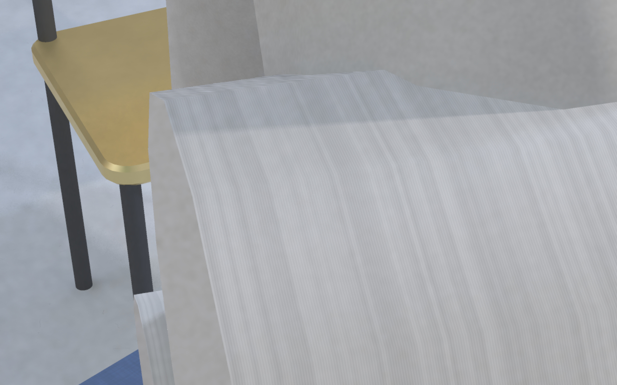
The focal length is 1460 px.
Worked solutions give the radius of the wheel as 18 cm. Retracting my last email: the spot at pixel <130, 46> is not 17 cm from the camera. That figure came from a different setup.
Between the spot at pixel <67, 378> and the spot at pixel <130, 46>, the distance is 51.6 cm.
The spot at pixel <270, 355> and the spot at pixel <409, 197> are 2.7 cm apart.
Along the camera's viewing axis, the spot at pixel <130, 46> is 212.9 cm out.
